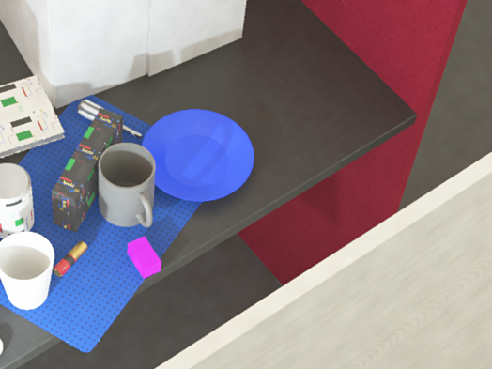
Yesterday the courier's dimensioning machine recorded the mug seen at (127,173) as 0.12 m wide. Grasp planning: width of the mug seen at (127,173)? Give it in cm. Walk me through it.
Physical span = 12.0 cm (given)
No estimate is needed, so the answer is 12.0 cm.
